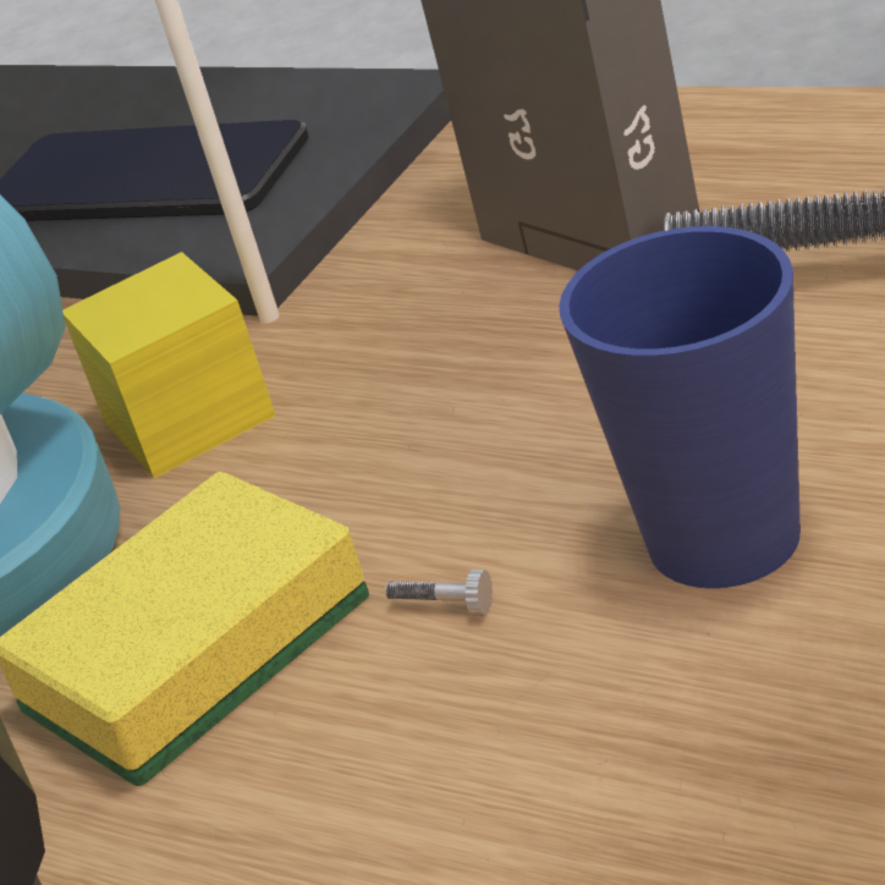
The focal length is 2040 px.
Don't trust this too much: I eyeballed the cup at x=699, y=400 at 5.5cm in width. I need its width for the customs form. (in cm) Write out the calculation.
Distance ~ 60.0 cm
Opposite edges: (596, 410), (796, 404)
Size in pixels = sqrt((796 - 596)**2 + (410 - 404)**2) = 200 px
True size = distance * size in pixels / focal length = 60.0 * 200 / 2040 = 5.9 cm
